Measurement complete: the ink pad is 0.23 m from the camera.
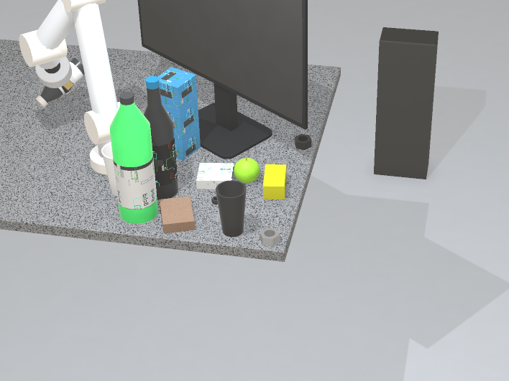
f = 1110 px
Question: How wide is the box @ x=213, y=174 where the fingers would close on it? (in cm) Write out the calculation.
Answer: Depth ≈ 260.8 cm
Edges: (197, 176), (234, 176)
Size in the image = 234 - 197 = 37 px
Actual size = depth · size in the image / focal length = 260.8 · 37 / 1110 = 8.7 cm
